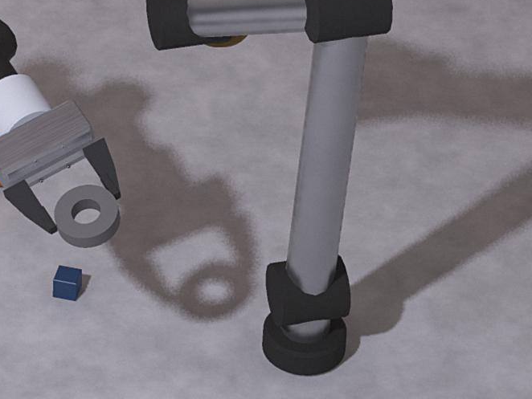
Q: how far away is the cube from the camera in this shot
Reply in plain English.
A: The depth is 4 metres.
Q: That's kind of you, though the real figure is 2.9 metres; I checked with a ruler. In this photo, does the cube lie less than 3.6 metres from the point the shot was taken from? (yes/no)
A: yes
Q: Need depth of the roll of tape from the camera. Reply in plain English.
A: 2.6 metres.
